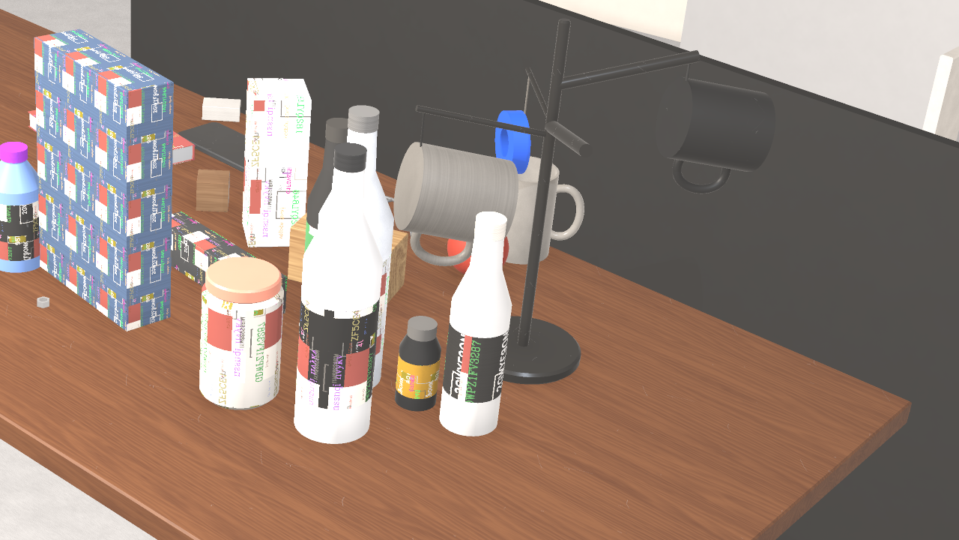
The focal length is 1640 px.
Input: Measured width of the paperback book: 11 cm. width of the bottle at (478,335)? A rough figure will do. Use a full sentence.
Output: Edge to edge, the bottle at (478,335) spans 6 cm.
